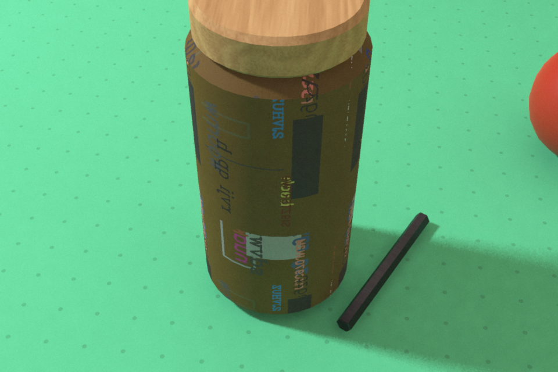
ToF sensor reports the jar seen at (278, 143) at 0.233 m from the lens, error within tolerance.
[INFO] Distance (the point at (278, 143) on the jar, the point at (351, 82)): 0.031 m
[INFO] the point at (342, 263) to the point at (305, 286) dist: 0.021 m
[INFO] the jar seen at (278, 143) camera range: 0.233 m
